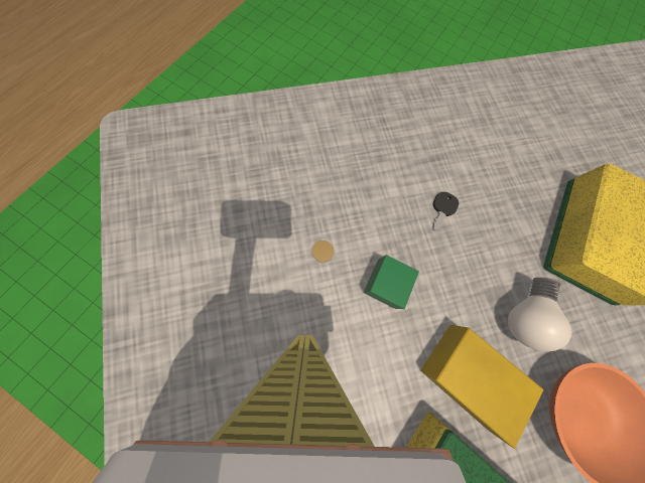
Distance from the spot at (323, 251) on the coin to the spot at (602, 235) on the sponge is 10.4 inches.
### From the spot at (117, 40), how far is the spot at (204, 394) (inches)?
75.8

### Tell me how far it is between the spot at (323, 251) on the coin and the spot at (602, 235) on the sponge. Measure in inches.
10.4

